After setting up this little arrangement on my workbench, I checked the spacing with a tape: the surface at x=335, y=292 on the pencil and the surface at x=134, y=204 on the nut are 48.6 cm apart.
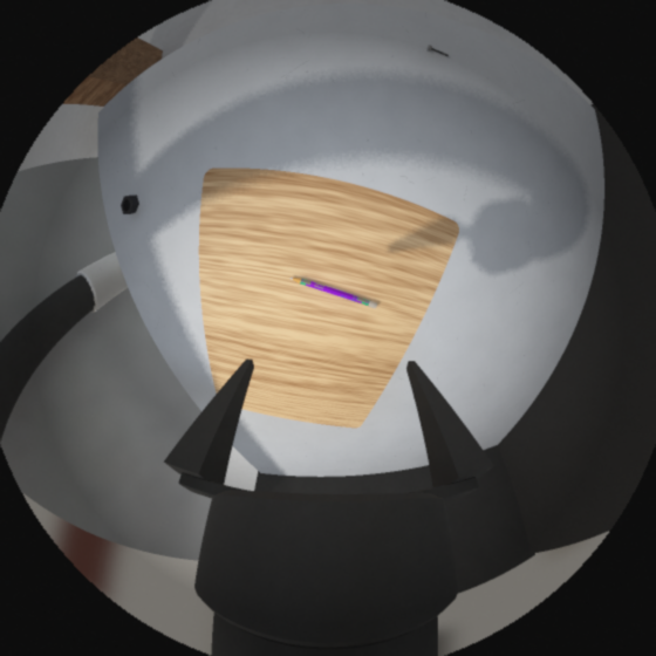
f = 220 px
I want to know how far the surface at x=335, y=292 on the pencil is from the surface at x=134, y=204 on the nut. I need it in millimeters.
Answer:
486 mm.
